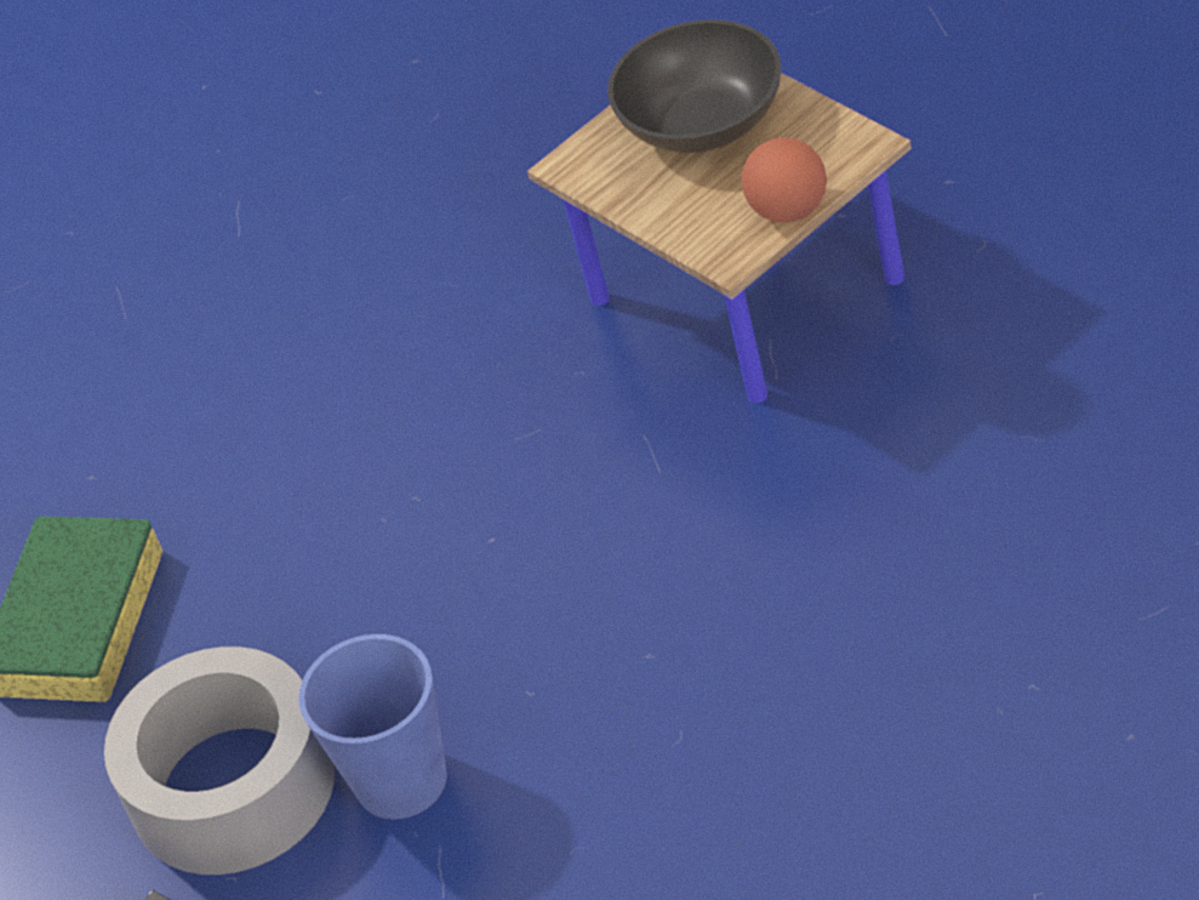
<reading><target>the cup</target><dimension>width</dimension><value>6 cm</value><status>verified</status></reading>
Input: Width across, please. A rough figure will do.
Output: 6 cm.
